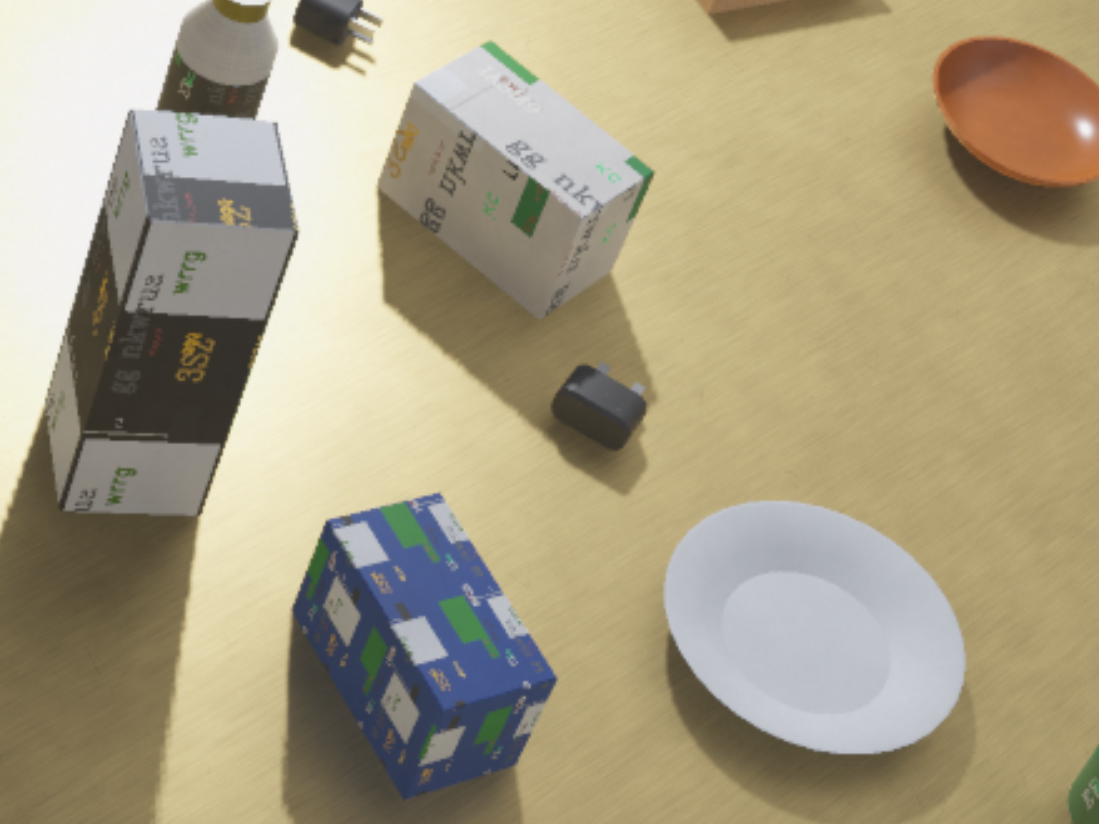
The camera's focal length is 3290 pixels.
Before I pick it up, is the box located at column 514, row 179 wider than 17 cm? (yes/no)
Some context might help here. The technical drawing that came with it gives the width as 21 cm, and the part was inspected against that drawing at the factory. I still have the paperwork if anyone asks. Yes.
